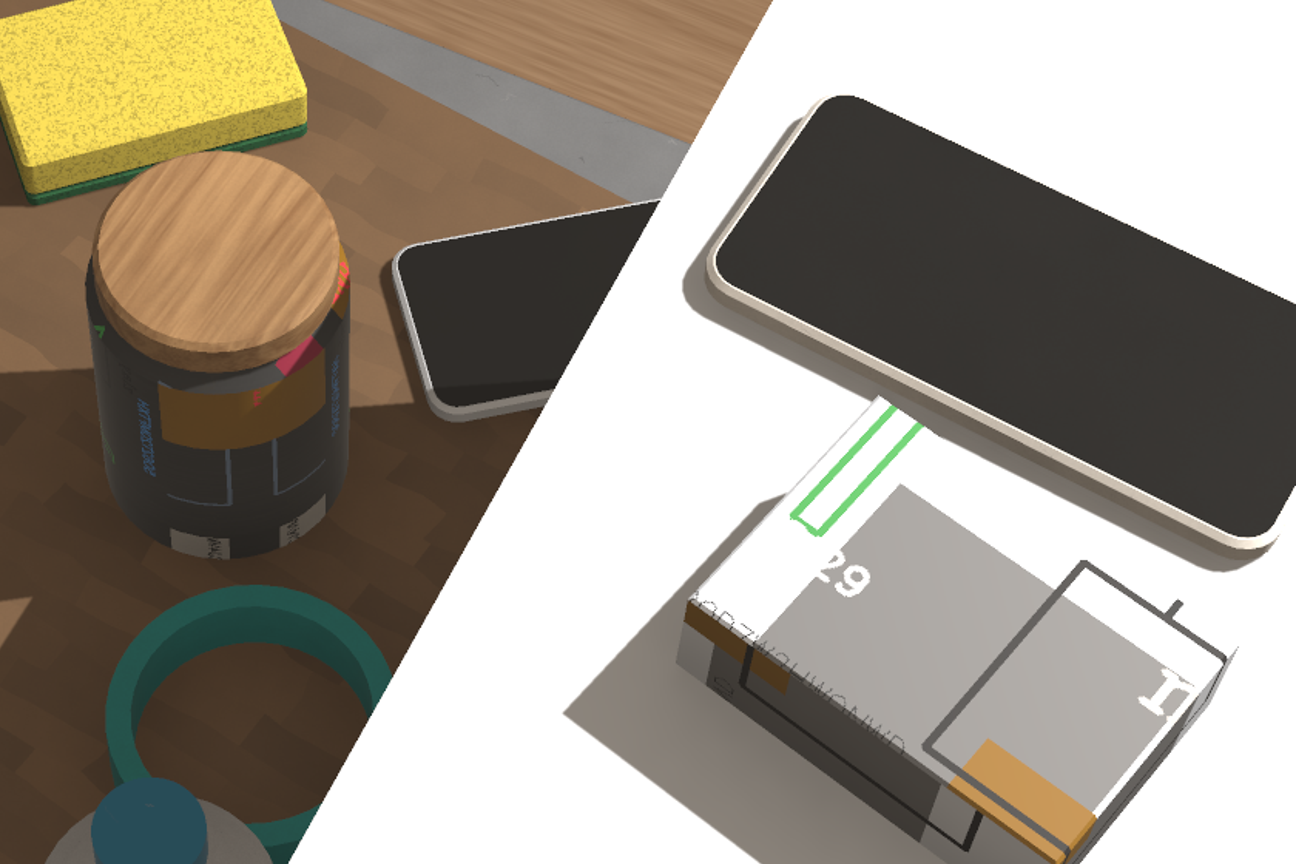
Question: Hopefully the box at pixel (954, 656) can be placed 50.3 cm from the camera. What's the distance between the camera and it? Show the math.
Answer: True size ≈ 9.6 cm
Endpoints: (768, 512), (1140, 787)
Apparent size = √((1140 − 768)² + (787 − 512)²) = 463 px
Focal length ≈ 3140 px
Distance from the camera = focal length × true size ÷ apparent size = 3140 × 9.6 ÷ 463 = 65.1 cm
